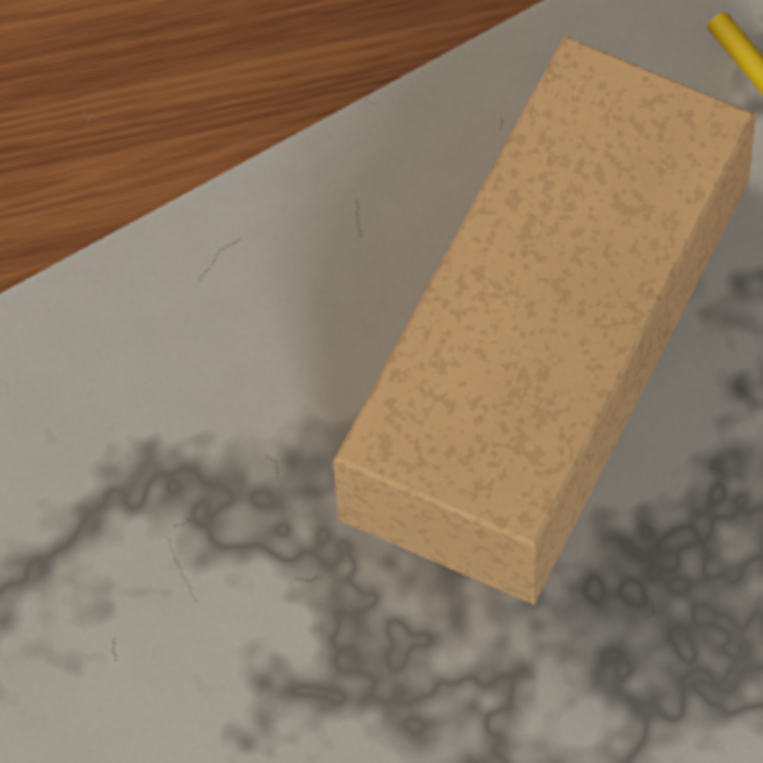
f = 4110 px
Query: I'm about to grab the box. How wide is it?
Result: 48 millimetres
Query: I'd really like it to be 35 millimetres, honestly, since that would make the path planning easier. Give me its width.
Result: 48 millimetres
